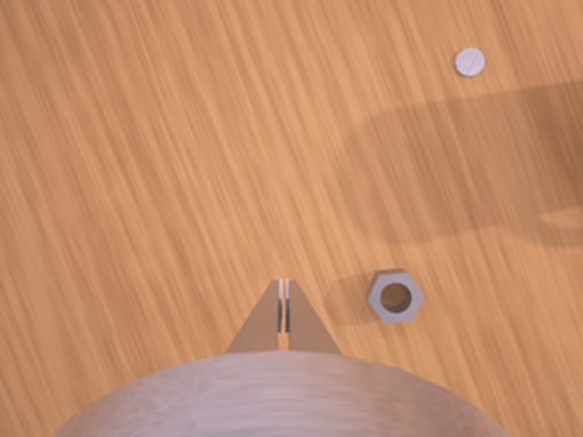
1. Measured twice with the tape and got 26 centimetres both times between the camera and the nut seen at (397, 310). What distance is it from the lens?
The camera is 26 centimetres from the nut seen at (397, 310).
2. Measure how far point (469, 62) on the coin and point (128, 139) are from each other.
Straight line: 23.7 centimetres.
